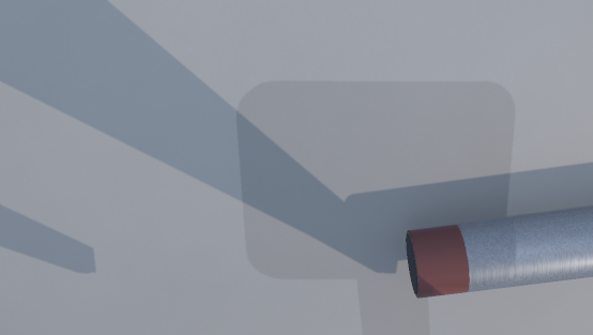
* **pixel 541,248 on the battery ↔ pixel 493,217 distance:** 0.7 in
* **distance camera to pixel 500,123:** 6.4 in
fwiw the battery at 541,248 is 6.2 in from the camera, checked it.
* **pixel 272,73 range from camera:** 6.1 in
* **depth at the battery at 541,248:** 6.2 in
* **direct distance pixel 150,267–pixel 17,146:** 1.9 in
